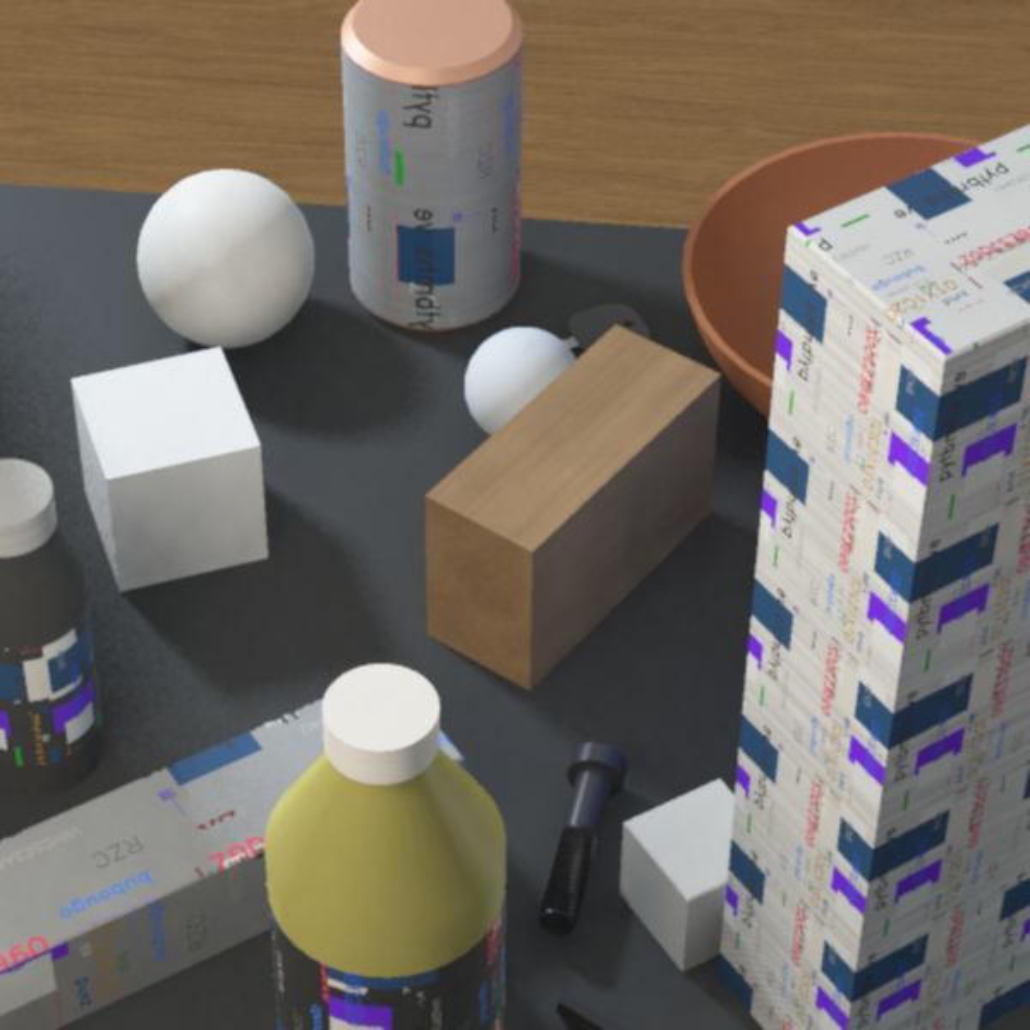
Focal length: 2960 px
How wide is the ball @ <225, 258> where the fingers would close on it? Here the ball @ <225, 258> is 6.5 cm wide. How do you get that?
True size ≈ 6.5 cm (your figure)
So the width is 6.5 cm.
